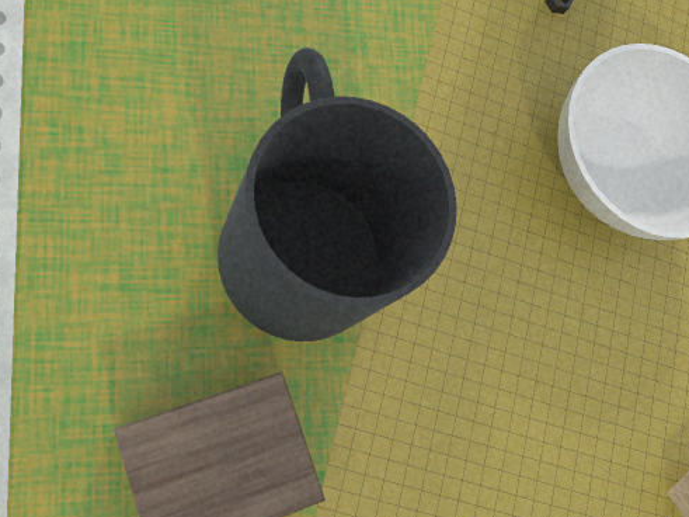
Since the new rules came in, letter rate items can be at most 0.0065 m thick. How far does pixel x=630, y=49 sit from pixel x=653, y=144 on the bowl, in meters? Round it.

0.06

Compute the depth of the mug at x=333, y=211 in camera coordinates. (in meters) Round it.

0.37

